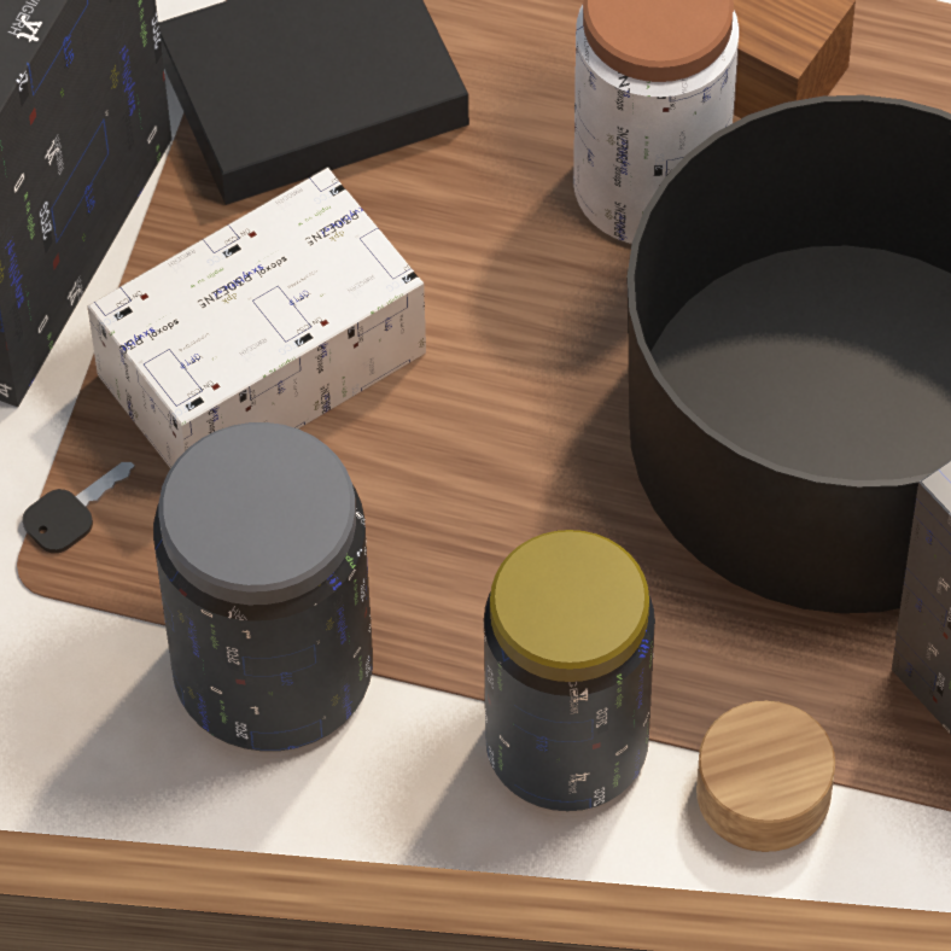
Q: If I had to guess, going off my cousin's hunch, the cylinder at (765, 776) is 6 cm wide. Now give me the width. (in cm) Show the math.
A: Distance from the camera ≈ 193.5 cm
Opposite edges: (697, 771), (833, 781)
Apparent size = sqrt((833 - 697)^2 + (781 - 771)^2) = 136 px
Focal length ≈ 4580 px
Real size = distance from the camera * apparent size / focal length = 193.5 * 136 / 4580 = 5.7 cm
